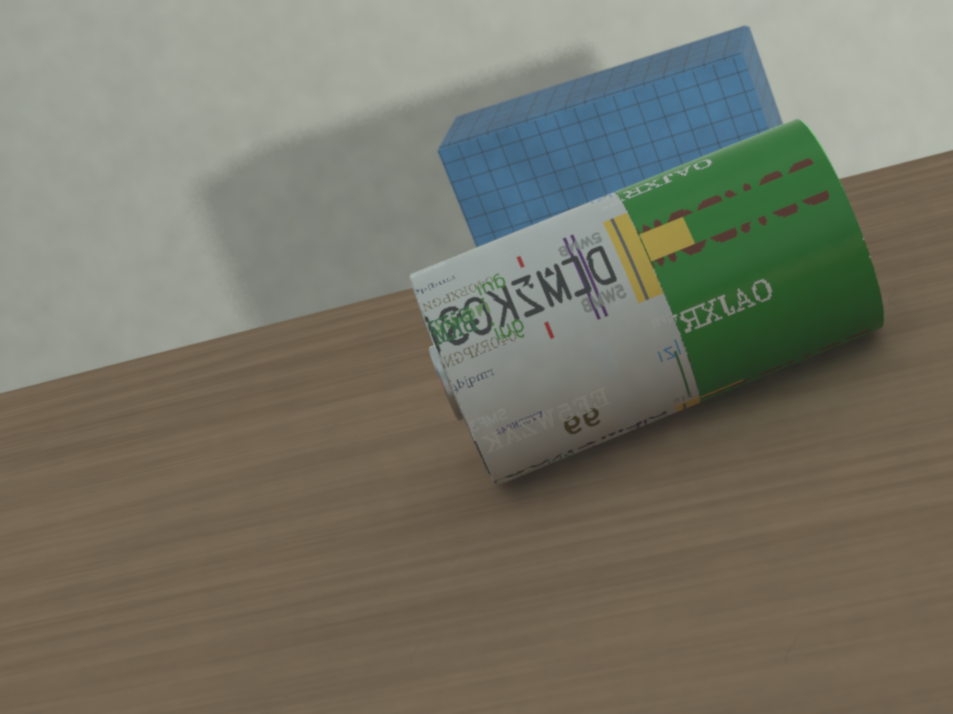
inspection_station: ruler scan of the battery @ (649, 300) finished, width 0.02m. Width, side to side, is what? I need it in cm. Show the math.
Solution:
Physical size = 2.0 cm (your figure)
So the width is 2.0 cm.
